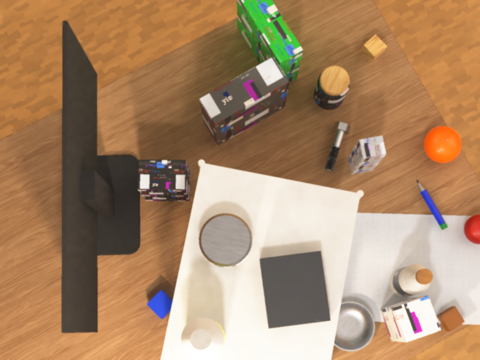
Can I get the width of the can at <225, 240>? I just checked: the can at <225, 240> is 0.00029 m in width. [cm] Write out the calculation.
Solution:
0.00029 m can't be right, so I'll go by the picture.
Depth ≈ 141.9 cm
Endpoints: (198, 243), (252, 237)
Apparent size = √((252 - 198)² + (243 - 237)²) = 54 px
Focal length ≈ 900 px
Physical size = depth × apparent size / focal length = 141.9 × 54 / 900 = 8.5 cm
